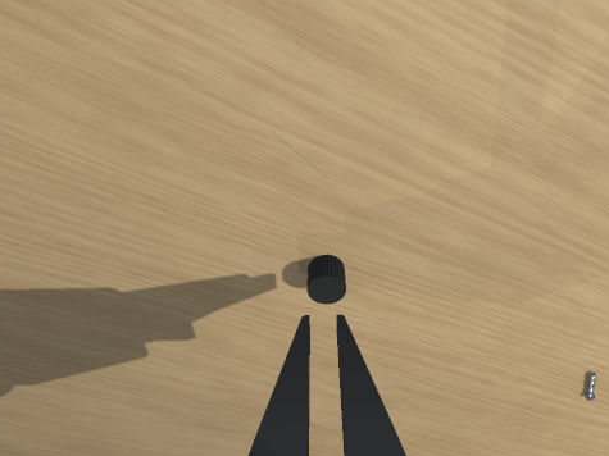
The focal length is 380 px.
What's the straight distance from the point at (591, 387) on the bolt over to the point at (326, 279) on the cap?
Around 19.4 cm.
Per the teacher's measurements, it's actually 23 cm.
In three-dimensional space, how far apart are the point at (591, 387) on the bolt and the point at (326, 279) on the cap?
23 cm.
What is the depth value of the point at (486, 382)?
Around 27.5 cm.
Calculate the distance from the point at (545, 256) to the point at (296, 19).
Around 17.8 cm.
